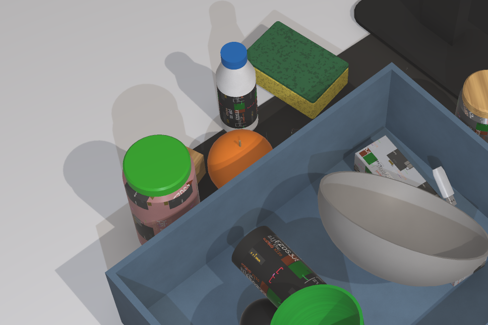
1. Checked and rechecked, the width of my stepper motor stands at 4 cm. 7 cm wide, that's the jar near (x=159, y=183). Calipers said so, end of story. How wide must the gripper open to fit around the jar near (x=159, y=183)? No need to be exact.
7 cm
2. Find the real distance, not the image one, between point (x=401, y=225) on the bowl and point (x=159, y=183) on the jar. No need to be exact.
27 cm
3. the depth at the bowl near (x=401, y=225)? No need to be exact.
113 cm
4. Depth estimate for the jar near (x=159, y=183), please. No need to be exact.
103 cm
